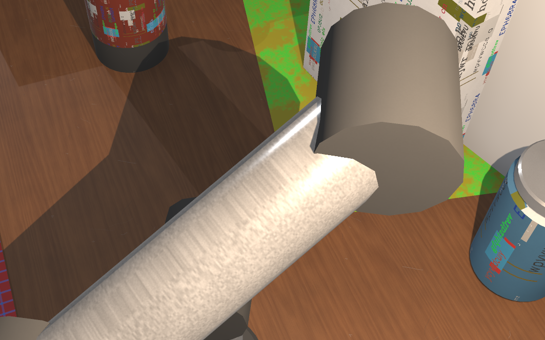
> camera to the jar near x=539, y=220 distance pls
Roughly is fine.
about 23 inches
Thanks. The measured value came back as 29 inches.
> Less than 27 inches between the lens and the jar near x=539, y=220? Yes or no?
no
